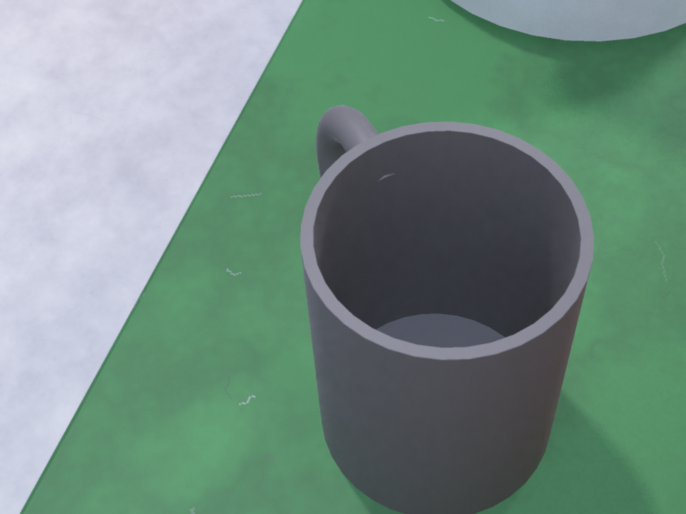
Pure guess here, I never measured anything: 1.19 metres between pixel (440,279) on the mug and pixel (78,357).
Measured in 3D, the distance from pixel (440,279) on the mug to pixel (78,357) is 1.081 metres.
